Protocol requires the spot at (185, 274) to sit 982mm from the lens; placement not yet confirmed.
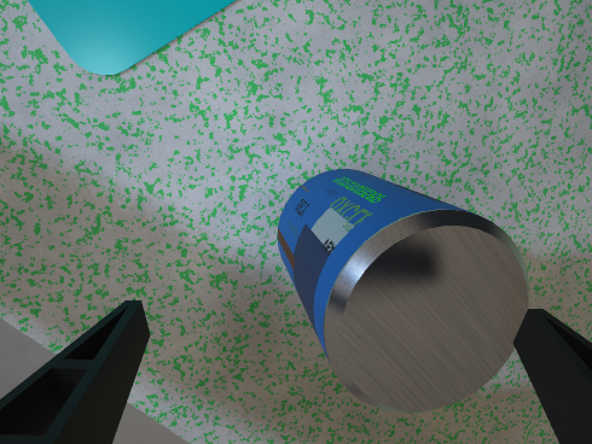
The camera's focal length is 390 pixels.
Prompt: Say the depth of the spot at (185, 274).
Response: About 221mm.

